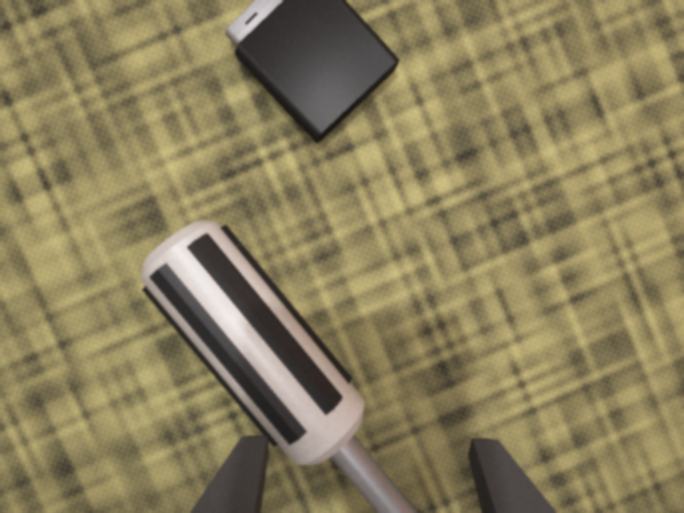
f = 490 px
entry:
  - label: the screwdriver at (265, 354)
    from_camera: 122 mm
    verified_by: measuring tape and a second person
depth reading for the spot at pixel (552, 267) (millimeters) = 149
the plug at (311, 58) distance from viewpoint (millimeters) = 135
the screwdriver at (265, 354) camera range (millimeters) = 122
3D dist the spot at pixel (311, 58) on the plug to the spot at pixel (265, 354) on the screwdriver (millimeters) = 81
